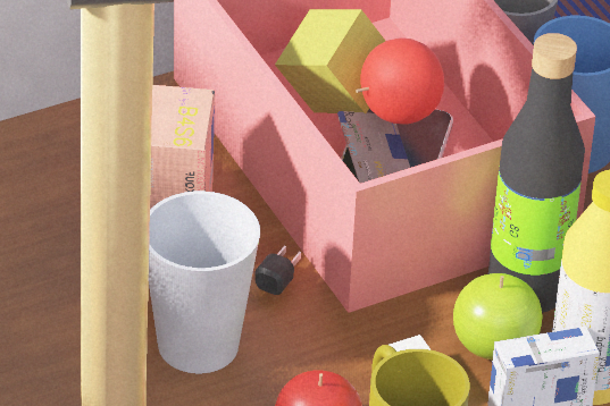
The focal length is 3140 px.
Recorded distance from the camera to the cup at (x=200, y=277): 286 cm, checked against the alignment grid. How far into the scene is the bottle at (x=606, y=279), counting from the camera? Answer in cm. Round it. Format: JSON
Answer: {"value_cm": 284}
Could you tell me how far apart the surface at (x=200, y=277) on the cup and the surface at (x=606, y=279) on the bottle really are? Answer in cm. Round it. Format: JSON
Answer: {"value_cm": 37}
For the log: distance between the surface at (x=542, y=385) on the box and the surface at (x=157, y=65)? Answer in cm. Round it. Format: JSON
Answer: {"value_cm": 103}
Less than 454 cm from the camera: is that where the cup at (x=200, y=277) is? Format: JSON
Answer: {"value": true}
